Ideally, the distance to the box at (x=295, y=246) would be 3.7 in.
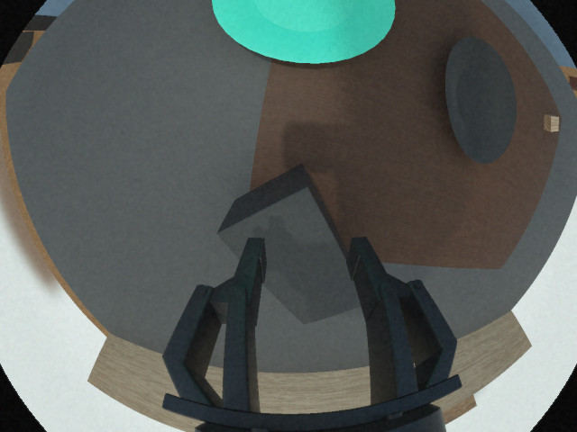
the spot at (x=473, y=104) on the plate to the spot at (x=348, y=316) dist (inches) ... 15.3
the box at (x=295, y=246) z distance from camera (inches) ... 6.4
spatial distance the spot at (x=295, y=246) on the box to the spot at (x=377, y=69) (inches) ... 7.2
